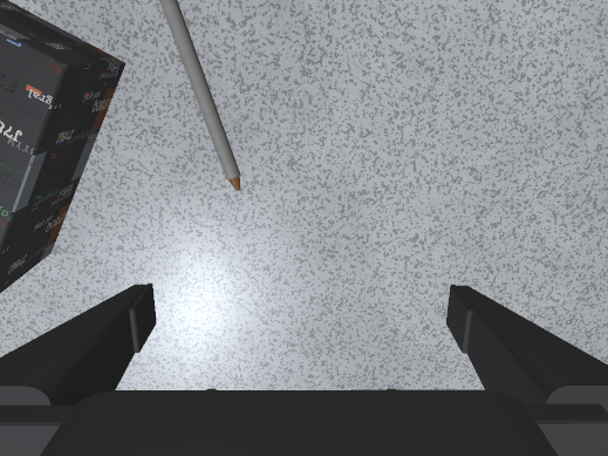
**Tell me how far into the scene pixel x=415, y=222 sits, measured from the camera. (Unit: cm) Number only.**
27

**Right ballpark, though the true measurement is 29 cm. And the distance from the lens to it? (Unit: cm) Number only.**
29

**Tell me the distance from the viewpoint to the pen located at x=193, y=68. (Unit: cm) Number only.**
25.3

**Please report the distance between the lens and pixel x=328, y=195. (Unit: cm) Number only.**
28.4

